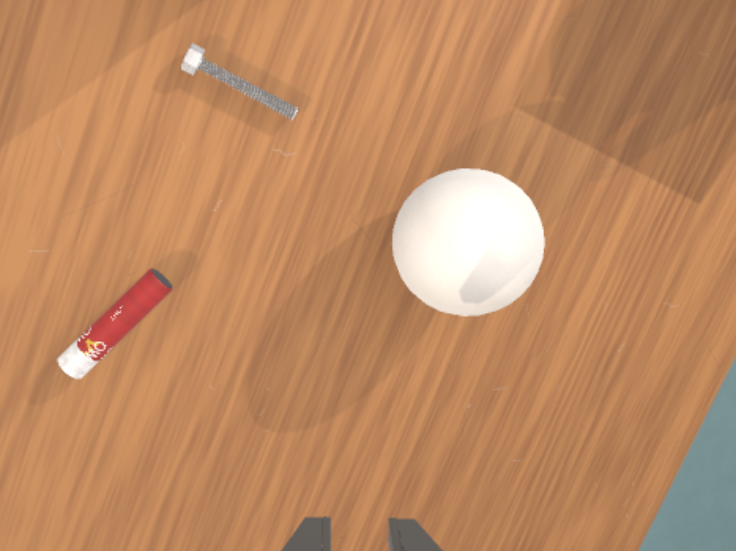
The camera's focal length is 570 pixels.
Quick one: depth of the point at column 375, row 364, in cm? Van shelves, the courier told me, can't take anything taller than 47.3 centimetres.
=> 23 centimetres
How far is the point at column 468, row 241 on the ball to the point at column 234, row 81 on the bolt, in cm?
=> 9.2 centimetres
